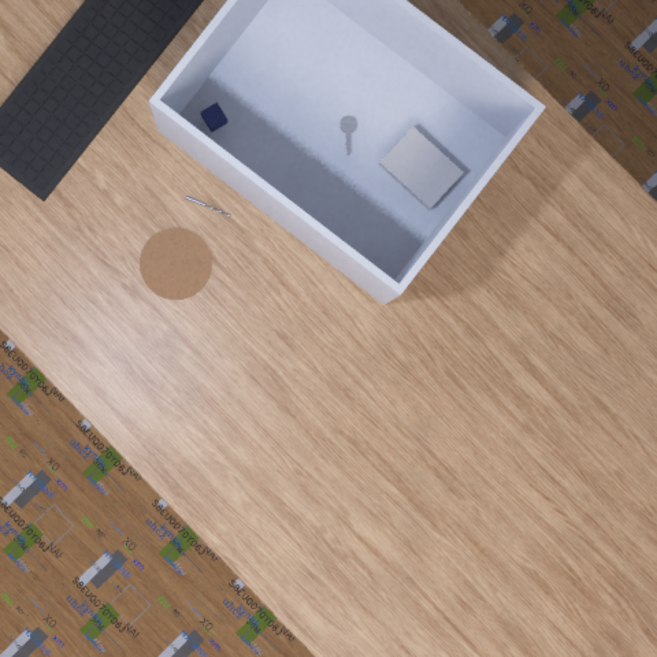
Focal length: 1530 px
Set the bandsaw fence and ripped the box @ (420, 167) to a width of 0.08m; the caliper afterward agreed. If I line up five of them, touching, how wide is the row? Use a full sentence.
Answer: It works out to 0.4m.
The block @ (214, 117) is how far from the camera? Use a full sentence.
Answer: The camera sees the block @ (214, 117) at a depth of 1.83m.
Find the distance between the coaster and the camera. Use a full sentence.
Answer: Along the camera's viewing axis, the coaster is 1.85m out.
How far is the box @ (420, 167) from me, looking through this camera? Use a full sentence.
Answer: The box @ (420, 167) sits 1.83m from the camera.
